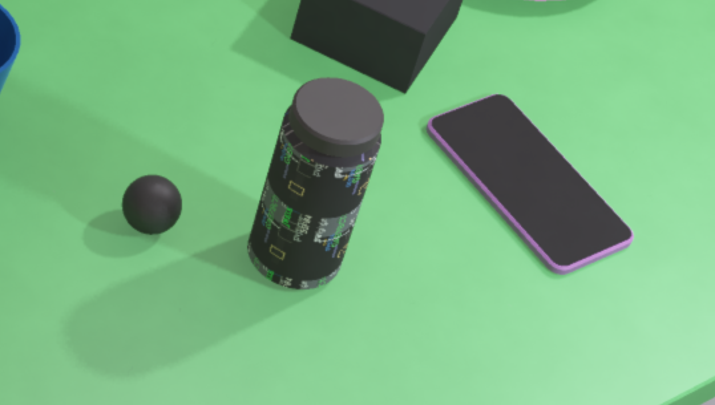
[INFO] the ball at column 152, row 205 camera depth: 1.58m
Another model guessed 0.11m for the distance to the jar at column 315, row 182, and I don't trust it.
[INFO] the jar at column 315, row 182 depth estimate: 1.52m
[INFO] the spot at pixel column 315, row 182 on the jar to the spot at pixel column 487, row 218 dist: 0.2m
